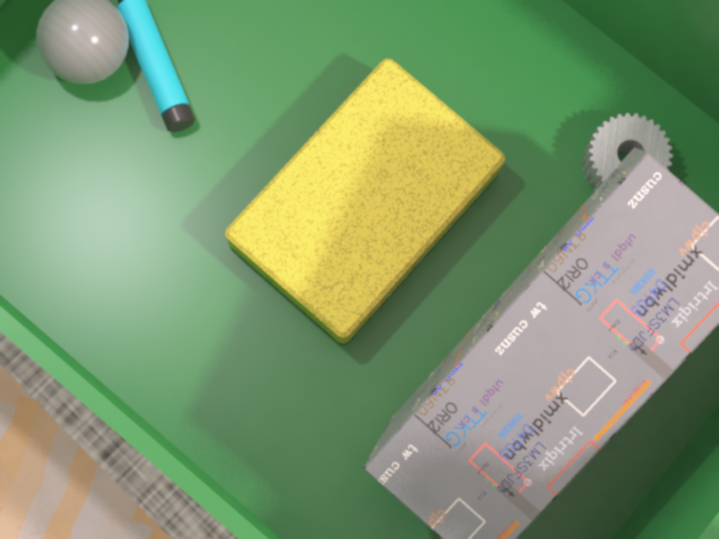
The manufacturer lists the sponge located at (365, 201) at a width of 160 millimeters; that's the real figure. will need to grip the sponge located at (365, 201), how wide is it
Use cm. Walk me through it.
Actual size = 16.0 cm (from the question)
Answer: 16.0 cm
